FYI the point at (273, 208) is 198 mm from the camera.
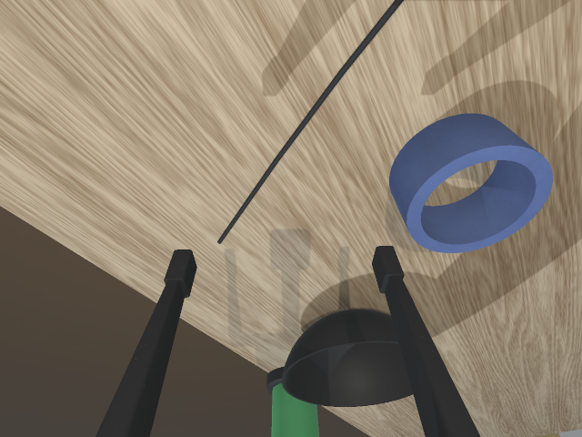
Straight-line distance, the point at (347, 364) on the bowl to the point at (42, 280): 1138 mm.
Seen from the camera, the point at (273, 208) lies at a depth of 198 mm.
